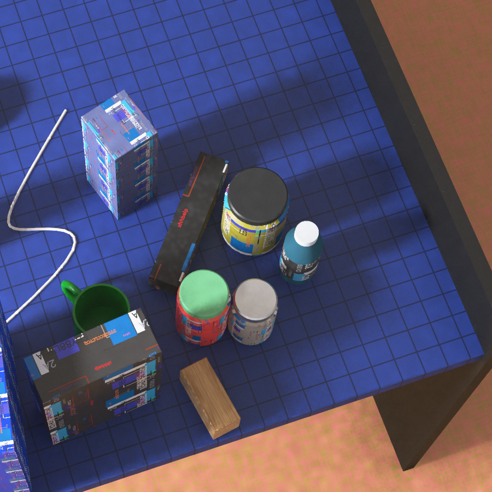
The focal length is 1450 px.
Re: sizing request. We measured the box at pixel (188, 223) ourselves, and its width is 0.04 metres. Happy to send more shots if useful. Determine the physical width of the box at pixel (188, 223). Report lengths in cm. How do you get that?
Actual size ≈ 4.0 cm (your figure)
Answer: 4.0 cm
